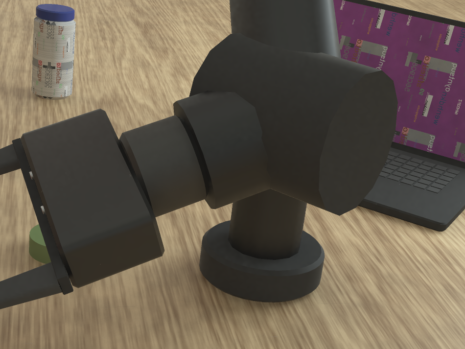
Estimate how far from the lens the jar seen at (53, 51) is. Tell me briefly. Somewhere near 1.29 m.
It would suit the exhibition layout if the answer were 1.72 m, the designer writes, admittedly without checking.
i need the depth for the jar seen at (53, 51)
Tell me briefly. The camera is 1.29 m from the jar seen at (53, 51).
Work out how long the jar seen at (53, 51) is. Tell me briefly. About 0.14 m.
